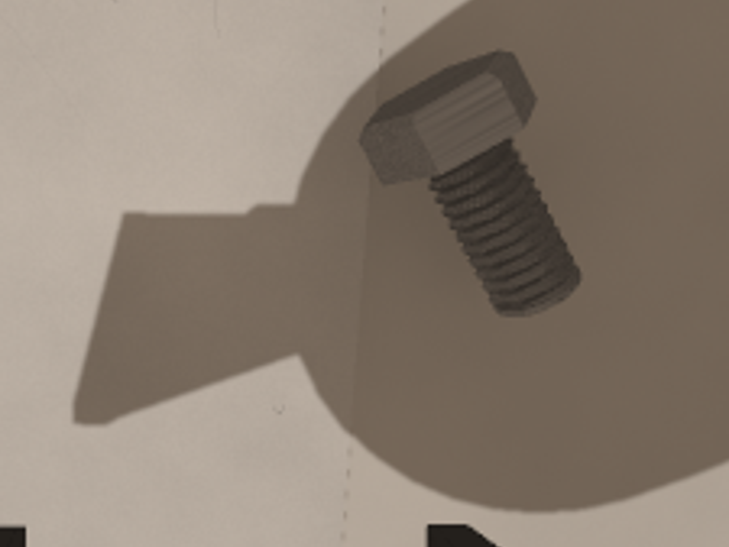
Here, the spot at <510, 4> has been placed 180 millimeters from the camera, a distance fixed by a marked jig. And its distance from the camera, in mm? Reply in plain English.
The distance between the lens and the spot at <510, 4> is 180 millimeters.
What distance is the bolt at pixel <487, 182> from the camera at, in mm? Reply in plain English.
The scene depth at the bolt at pixel <487, 182> is 166 millimeters.
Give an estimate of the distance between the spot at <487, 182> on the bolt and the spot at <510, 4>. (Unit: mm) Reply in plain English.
Measured in 3D, the distance from the spot at <487, 182> on the bolt to the spot at <510, 4> is 37 millimeters.
